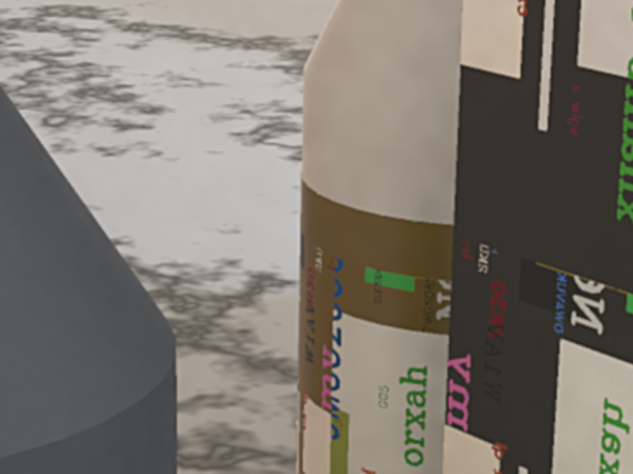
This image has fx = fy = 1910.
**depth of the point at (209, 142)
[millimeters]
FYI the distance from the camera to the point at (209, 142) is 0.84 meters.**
840

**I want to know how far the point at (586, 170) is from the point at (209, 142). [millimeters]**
575

